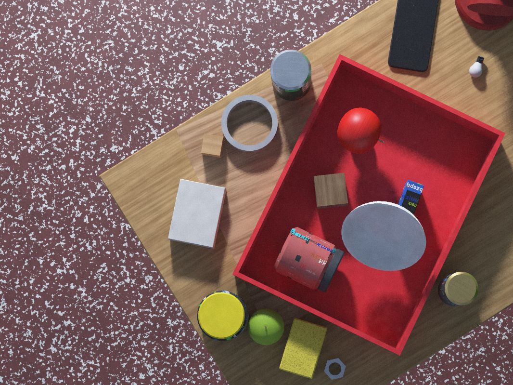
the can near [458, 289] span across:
0.05 metres.
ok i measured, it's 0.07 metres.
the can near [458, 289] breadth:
0.07 metres.
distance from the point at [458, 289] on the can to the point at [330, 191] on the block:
0.37 metres.
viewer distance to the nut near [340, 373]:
3.32 metres.
